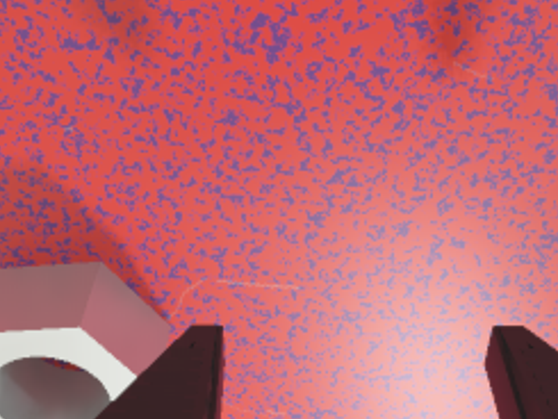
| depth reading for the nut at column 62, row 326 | 15 centimeters. |
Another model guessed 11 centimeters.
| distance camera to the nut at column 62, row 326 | 15 centimeters. |
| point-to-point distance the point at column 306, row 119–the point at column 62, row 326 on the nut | 6 centimeters. |
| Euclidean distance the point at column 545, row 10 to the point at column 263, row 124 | 5 centimeters. |
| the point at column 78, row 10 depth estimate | 14 centimeters. |
